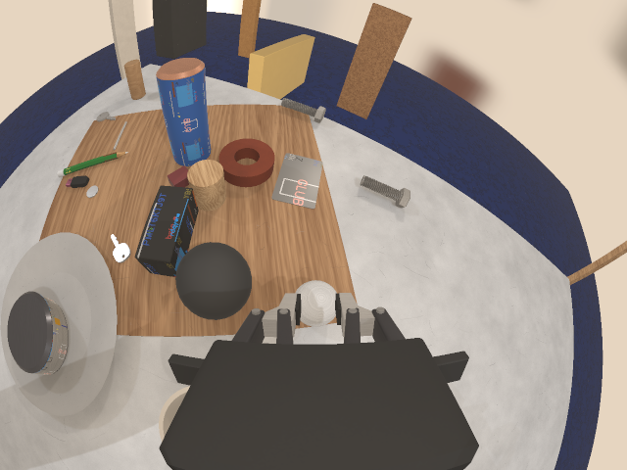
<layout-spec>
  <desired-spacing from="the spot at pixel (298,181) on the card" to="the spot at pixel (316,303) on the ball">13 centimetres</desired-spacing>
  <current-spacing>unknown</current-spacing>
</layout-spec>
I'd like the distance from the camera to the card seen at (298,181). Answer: 31.4 centimetres.
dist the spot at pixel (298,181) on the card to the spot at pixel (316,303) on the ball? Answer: 17 centimetres.
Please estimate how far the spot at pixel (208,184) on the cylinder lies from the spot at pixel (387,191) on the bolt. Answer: 22.3 centimetres.
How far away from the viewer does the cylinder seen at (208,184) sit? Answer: 23.2 centimetres.
